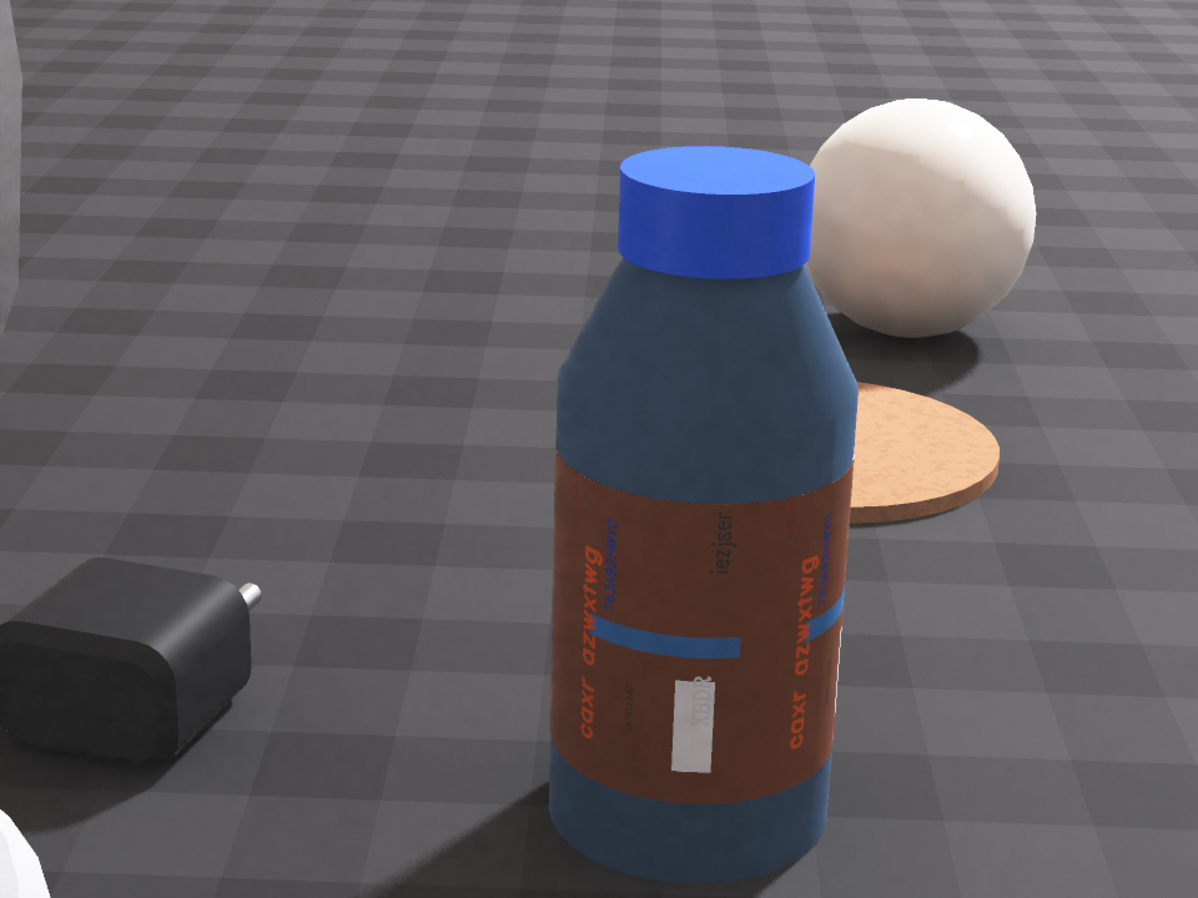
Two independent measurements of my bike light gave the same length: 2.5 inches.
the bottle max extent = 4.7 inches
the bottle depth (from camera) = 13 inches
